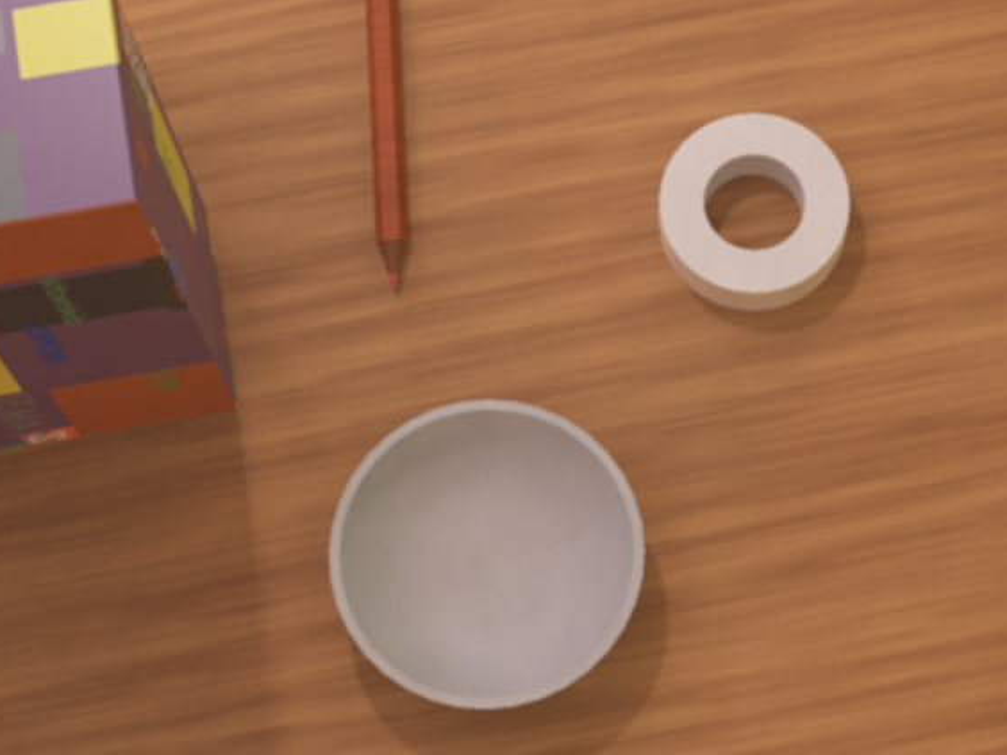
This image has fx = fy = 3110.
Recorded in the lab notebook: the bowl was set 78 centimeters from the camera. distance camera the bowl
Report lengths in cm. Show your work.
Distance from the camera = 78.0 cm (given)
So the depth is 78.0 cm.
